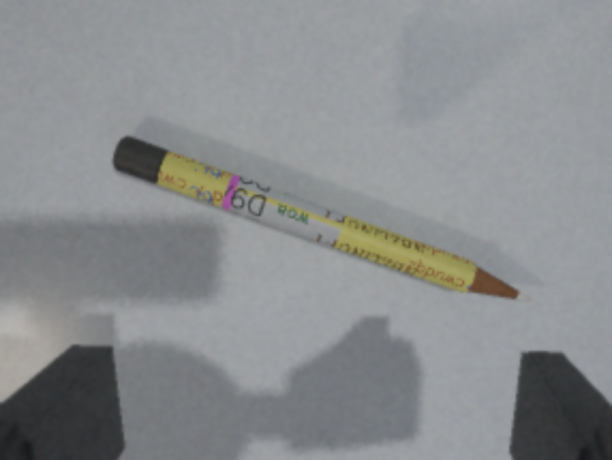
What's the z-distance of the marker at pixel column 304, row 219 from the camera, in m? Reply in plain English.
Maybe 0.179 m.
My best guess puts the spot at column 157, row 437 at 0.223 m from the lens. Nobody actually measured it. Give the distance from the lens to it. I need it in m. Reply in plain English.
Close to 0.215 m.
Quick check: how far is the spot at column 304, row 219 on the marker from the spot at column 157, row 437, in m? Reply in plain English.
Roughly 0.103 m.
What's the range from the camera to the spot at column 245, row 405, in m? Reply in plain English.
0.21 m, roughly.
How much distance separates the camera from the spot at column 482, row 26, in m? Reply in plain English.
Depth: 0.171 m.
